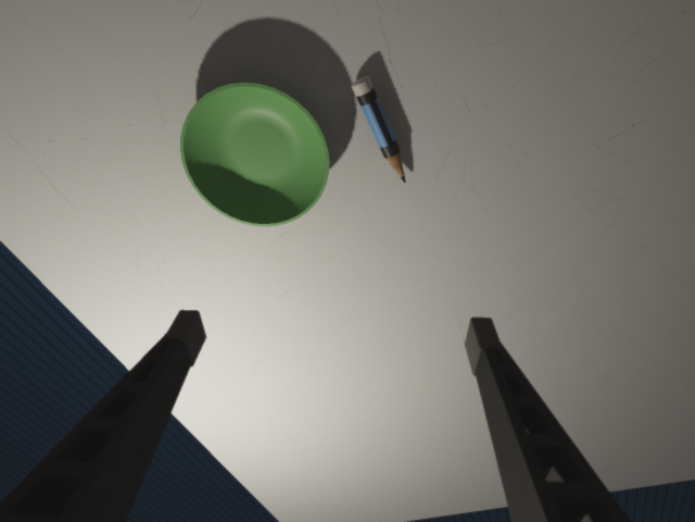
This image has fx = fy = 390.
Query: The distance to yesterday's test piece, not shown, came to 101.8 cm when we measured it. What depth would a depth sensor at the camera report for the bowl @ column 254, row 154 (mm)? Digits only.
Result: 384
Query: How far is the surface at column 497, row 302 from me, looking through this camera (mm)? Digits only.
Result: 494
